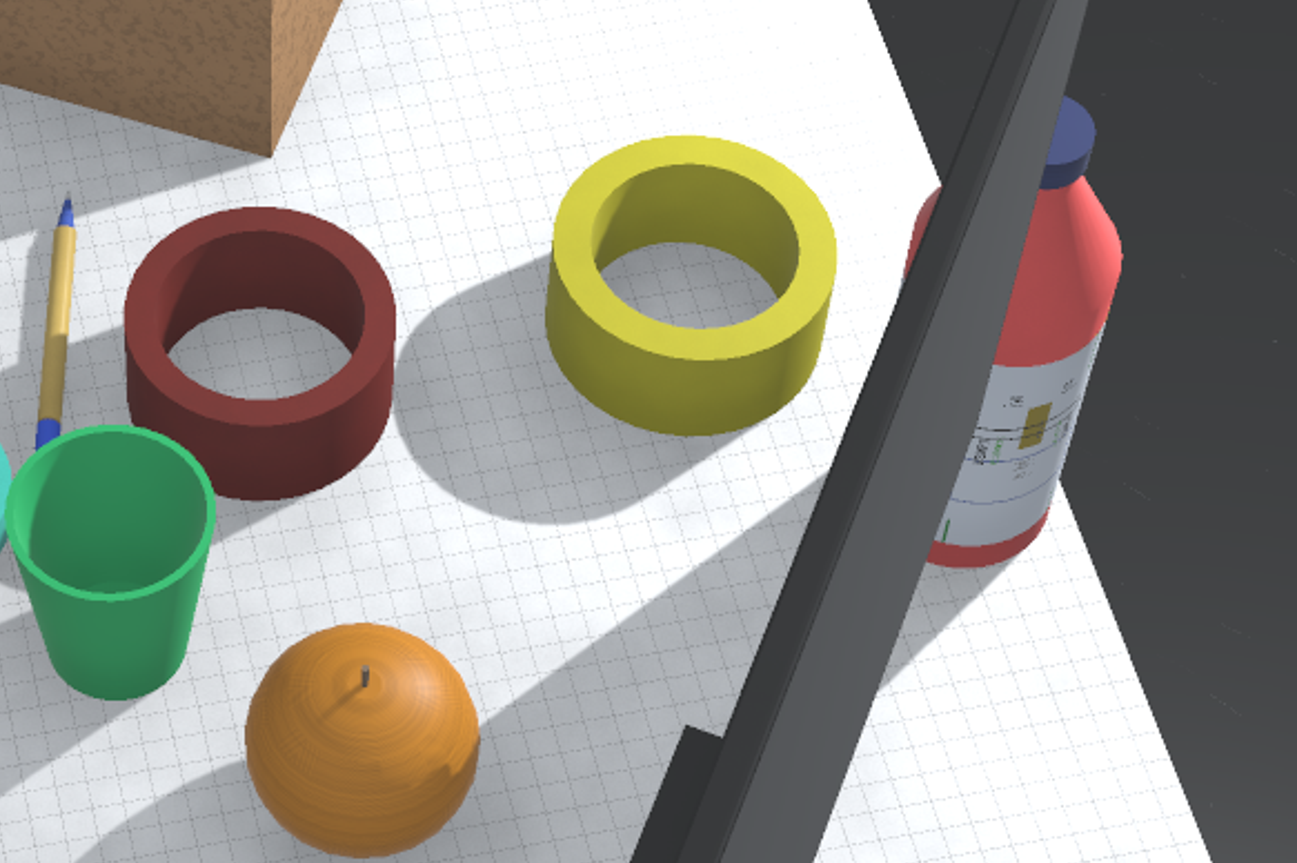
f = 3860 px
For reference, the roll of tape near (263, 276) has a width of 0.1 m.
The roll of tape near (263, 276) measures 0.1 m across.
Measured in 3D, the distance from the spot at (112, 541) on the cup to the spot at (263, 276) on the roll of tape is 0.14 m.
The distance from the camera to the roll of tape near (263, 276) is 1.5 m.
